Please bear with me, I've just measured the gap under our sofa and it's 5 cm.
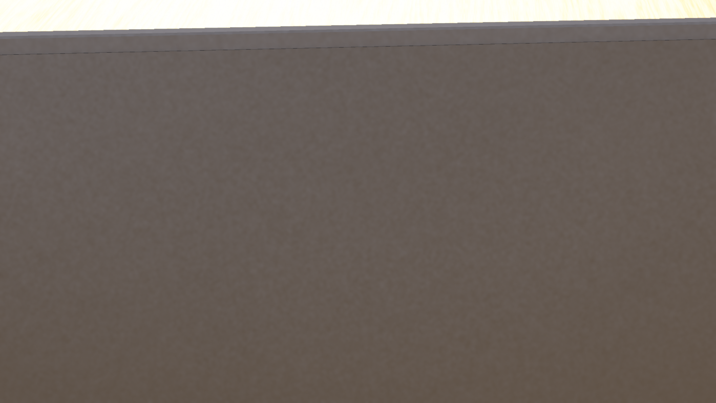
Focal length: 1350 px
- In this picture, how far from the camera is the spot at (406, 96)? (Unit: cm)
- I'd estimate 68.1cm.
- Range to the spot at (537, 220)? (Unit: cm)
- The spot at (537, 220) sits about 72.3cm away.
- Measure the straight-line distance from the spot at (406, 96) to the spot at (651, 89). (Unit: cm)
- It comes to 12.8cm.
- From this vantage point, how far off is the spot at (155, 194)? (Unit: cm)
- Roughly 69.1cm from the viewpoint.
